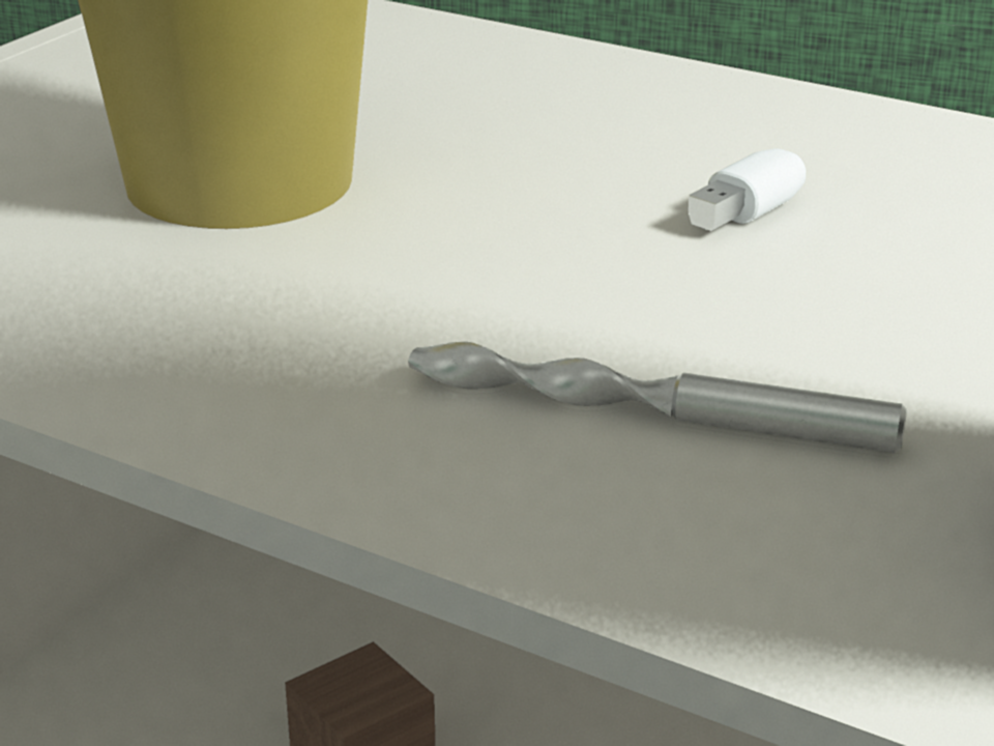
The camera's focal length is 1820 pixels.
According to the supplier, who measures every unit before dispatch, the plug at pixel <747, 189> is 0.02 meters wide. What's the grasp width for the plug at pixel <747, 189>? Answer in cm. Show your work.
True span = 2.0 cm (given)
There's nothing to calculate: the width is 2.0 cm.
